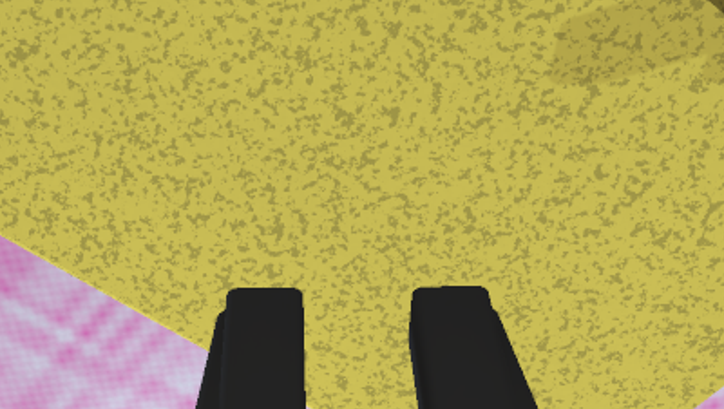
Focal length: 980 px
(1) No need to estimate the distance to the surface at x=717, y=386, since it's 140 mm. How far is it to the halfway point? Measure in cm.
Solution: 7 centimetres
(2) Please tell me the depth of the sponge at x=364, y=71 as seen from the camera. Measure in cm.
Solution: about 10.9 centimetres
